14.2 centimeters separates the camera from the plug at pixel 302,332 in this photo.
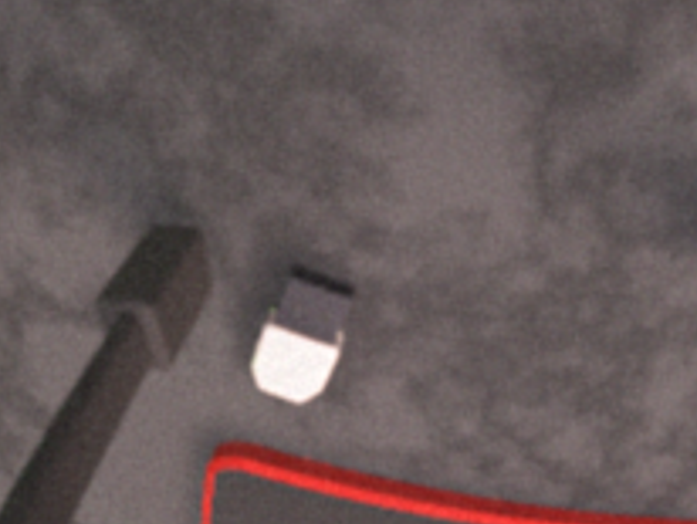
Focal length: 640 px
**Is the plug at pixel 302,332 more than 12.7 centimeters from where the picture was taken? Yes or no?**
Yes

